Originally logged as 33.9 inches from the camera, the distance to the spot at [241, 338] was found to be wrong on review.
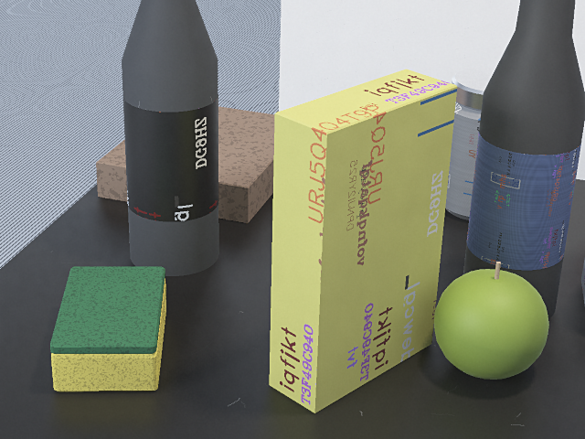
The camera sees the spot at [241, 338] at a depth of 26.2 inches.
